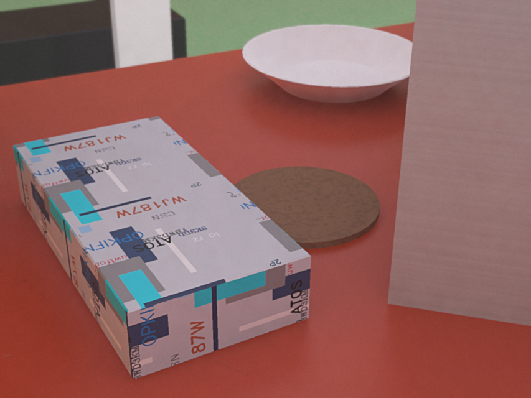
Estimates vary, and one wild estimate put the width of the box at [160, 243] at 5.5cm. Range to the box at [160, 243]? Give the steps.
Physical size ≈ 9.5 cm
Opposite edges: (75, 285), (234, 186)
Size in pixels = √((234 − 75)² + (285 − 186)²) = 187 px
Focal length ≈ 830 px
Distance = focal length × physical size / size in pixels = 830 × 9.5 / 187 = 42.2 cm
